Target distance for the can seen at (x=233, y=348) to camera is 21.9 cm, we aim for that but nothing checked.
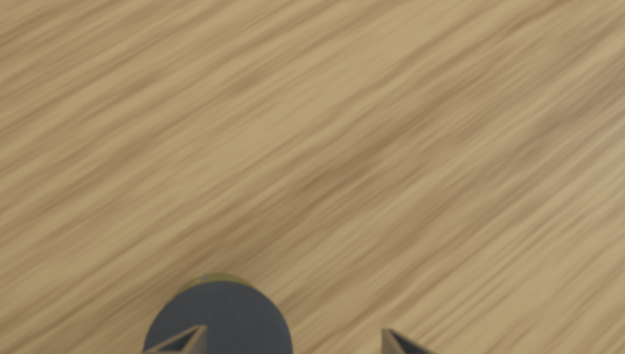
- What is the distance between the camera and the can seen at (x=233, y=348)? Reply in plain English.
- Looks like 25.8 cm.
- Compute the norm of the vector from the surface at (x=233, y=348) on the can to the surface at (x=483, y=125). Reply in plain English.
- Straight line: 27.3 cm.
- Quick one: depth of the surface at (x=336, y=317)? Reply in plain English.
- 38 cm.
